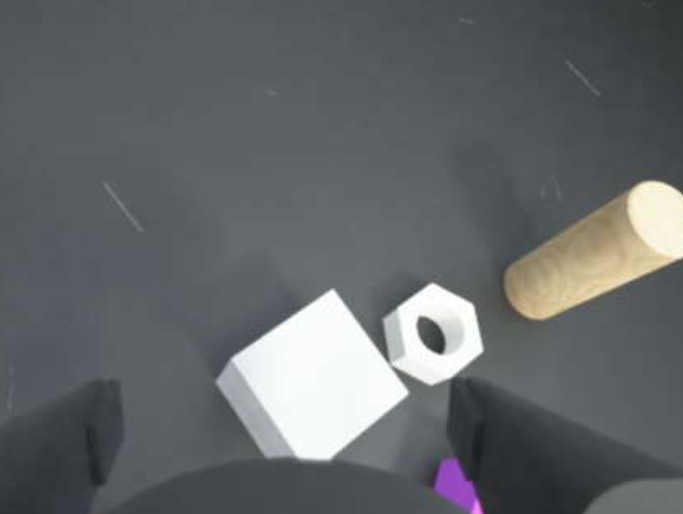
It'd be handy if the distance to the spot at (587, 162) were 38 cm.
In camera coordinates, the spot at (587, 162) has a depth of 32.2 cm.
